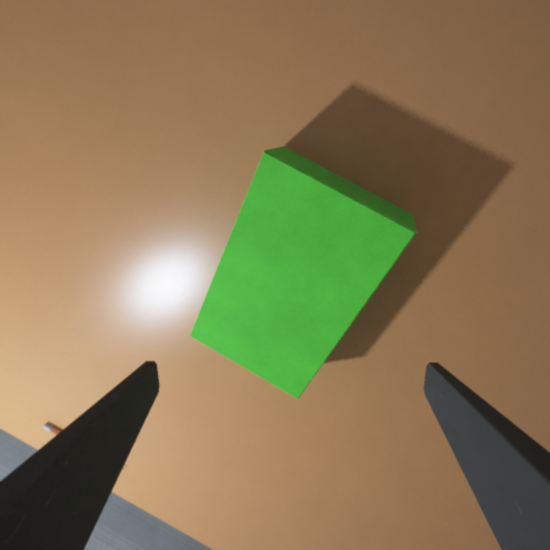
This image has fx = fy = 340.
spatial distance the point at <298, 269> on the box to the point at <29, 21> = 24.8 centimetres.
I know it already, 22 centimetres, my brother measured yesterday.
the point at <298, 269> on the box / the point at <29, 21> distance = 22 centimetres.
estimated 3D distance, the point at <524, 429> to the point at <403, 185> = 17.5 centimetres.
